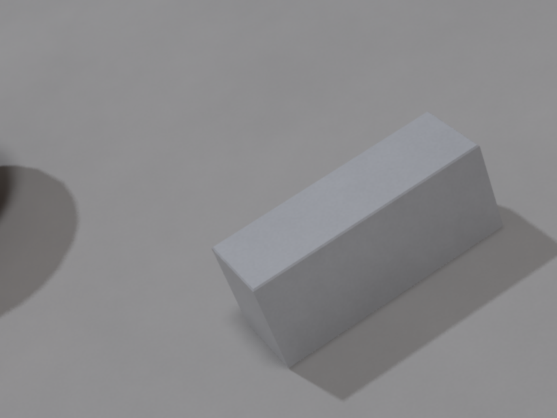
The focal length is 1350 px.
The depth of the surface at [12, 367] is 390 millimeters.
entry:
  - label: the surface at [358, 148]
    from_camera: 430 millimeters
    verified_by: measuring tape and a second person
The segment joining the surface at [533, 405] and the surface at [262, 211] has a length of 124 millimeters.
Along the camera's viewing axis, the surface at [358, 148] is 430 millimeters out.
